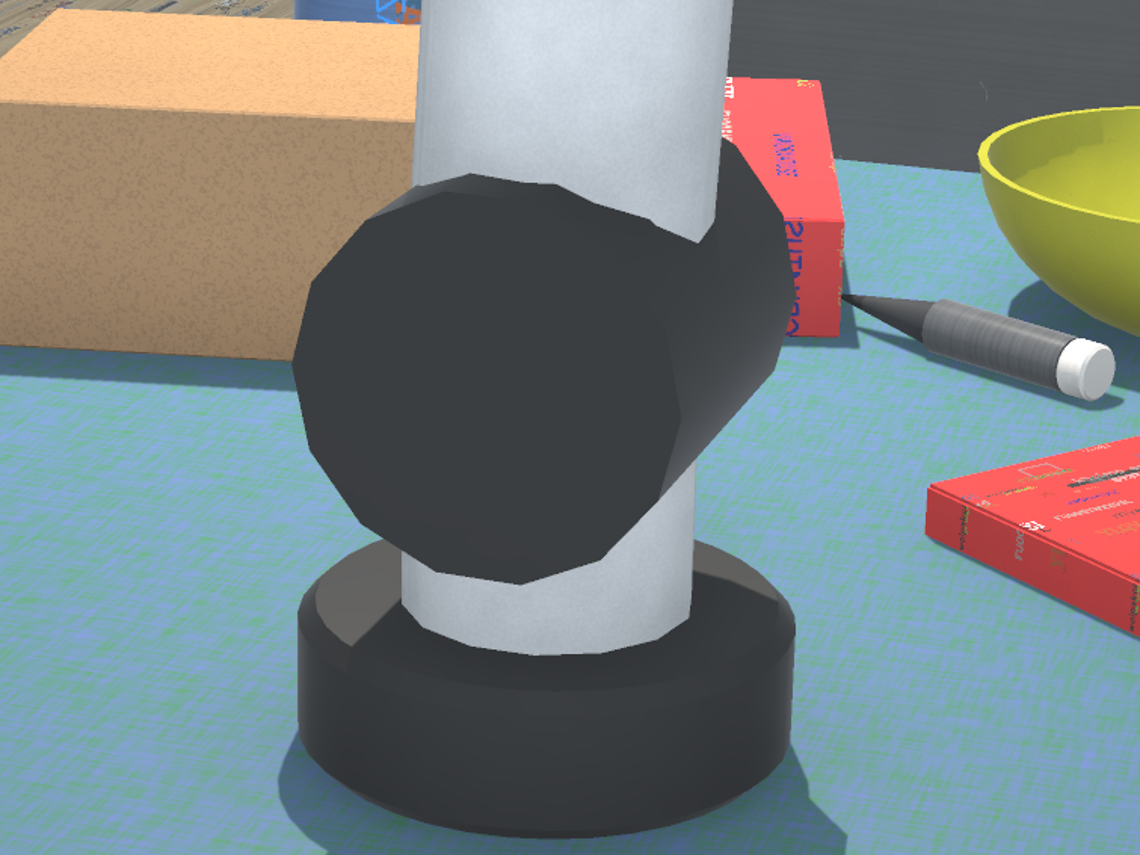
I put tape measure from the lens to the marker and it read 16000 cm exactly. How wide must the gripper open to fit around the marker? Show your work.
16000 cm can't be right, so I'll go by the picture.
Distance from the camera ≈ 107.3 cm
Endpoints: (969, 363), (985, 309)
Size in pixels = √((985 − 969)² + (363 − 309)²) = 56 px
Focal length ≈ 3480 px
Real size = distance from the camera × size in pixels / focal length = 107.3 × 56 / 3480 = 1.7 cm
